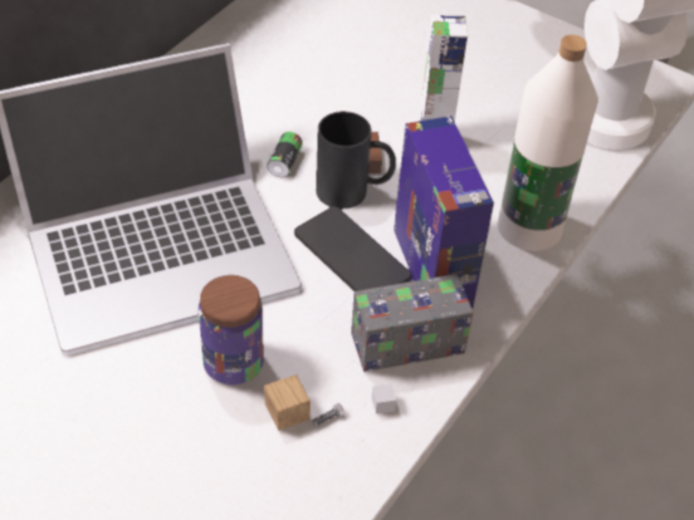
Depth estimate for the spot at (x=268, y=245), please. 1.5 metres
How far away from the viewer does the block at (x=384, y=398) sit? 1.33 metres
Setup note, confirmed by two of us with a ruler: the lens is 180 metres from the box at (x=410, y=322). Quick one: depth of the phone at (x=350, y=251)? 1.5 metres
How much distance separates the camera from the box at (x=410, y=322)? 180 metres can't be right. It looks like about 1.33 metres.
